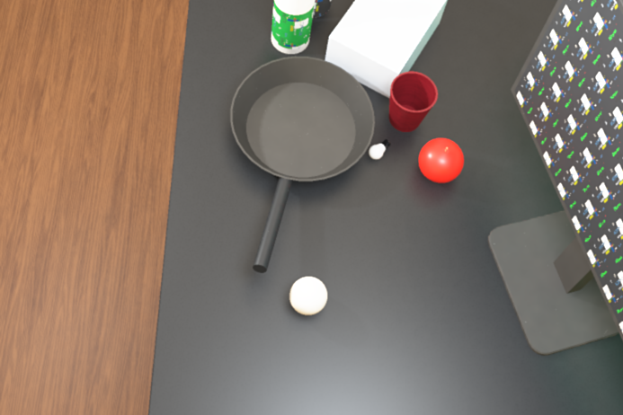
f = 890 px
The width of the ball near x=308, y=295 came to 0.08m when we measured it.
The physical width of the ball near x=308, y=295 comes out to 0.08m.
